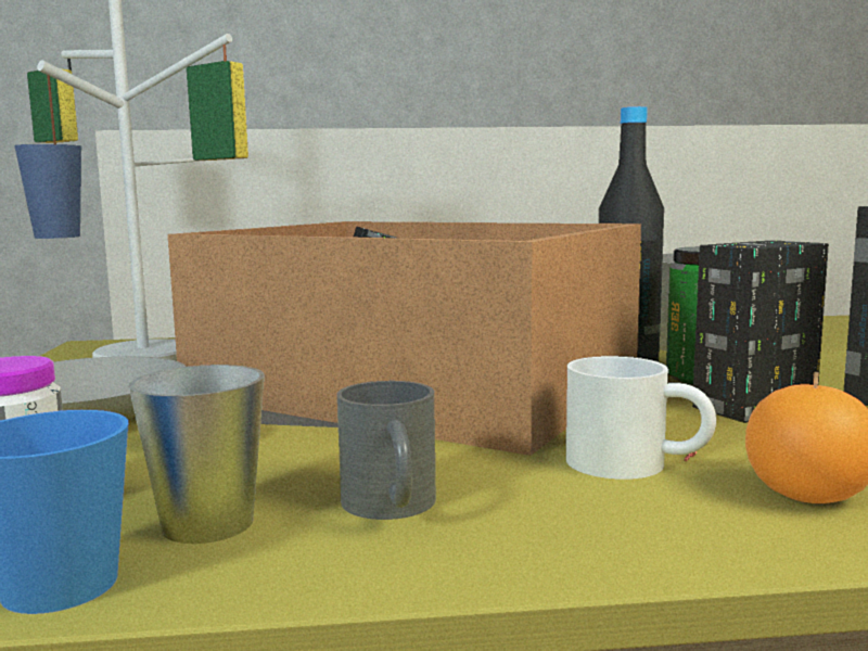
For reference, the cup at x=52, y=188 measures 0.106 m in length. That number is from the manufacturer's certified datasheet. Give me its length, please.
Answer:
That's given as 0.106 m.
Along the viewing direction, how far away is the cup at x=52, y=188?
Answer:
0.891 m.
